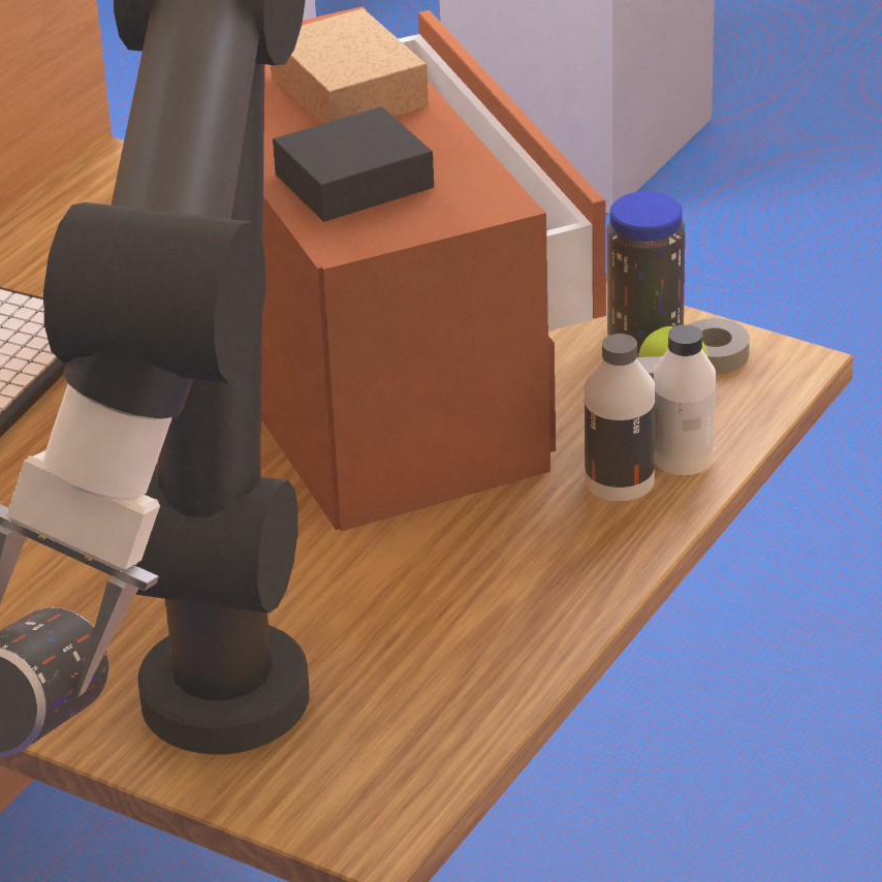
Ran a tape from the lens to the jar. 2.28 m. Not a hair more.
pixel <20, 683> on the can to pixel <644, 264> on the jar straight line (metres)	0.81
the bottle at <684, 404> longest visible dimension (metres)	0.11
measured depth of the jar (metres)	2.28
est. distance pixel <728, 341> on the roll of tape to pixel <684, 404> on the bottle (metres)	0.18
